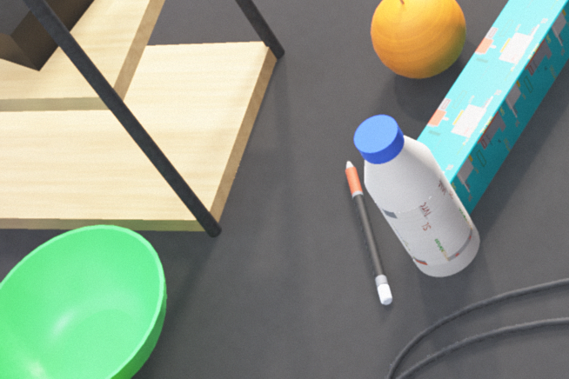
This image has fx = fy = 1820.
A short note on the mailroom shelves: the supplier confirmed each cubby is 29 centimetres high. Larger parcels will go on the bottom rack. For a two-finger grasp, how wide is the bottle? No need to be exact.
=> 5 centimetres
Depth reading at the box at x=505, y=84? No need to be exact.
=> 129 centimetres
